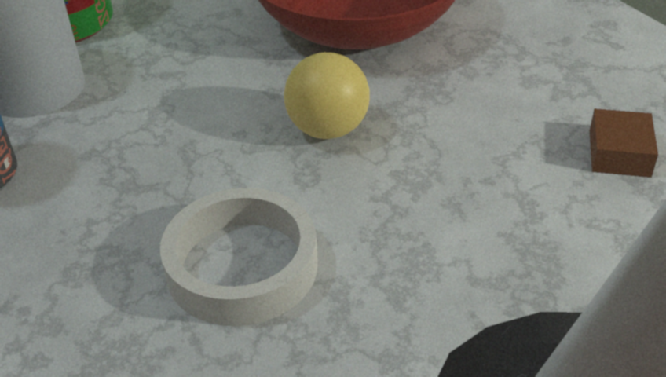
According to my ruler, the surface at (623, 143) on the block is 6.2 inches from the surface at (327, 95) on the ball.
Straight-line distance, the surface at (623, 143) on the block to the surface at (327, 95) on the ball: 6.2 inches.
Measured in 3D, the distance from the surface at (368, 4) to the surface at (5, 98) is 9.7 inches.
